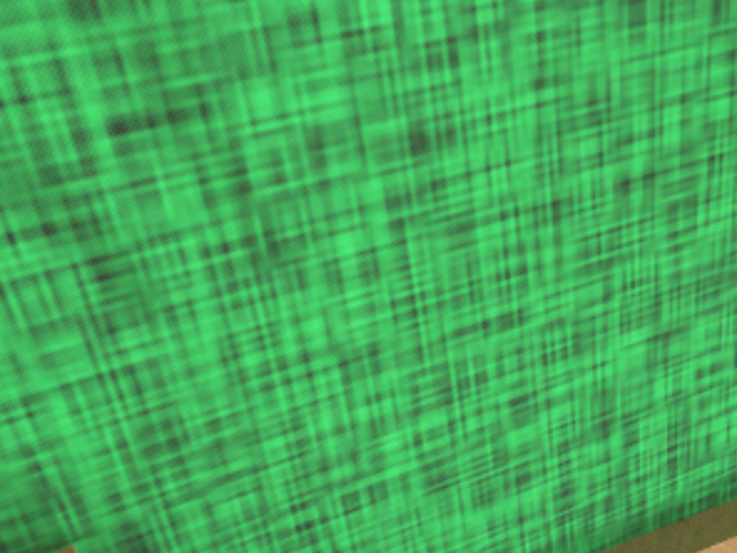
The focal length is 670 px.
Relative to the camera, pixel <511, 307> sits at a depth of 6.5 in.
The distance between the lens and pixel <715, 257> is 7.2 in.
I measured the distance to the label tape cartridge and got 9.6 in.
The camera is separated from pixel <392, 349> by 6.2 in.
